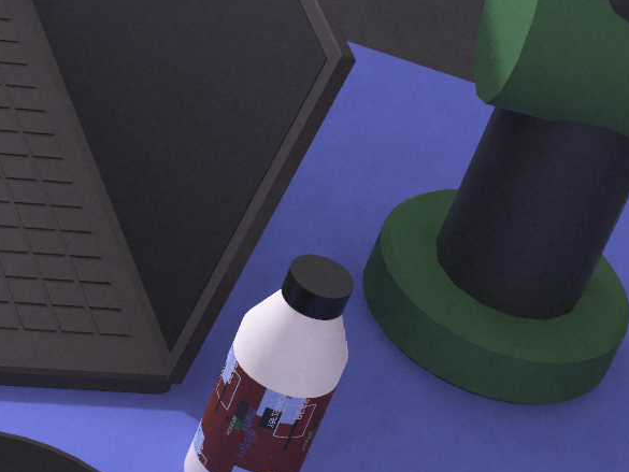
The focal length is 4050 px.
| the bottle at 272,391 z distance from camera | 1.81 m |
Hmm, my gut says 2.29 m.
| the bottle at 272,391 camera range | 1.81 m |
